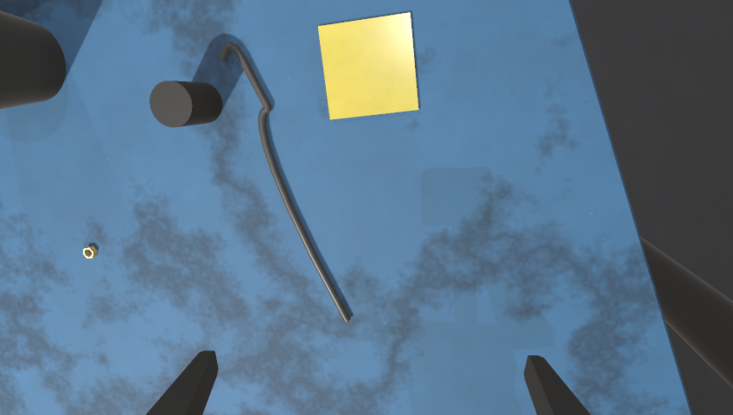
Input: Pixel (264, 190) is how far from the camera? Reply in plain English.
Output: 372 mm or so.
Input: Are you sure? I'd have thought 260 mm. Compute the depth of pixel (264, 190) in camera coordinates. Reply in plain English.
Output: It's about 372 mm away.
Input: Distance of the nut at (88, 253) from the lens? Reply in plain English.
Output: The nut at (88, 253) sits about 411 mm away.
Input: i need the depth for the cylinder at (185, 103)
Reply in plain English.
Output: Roughly 316 mm from the viewpoint.
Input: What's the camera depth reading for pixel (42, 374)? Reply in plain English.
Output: I'd estimate 455 mm.
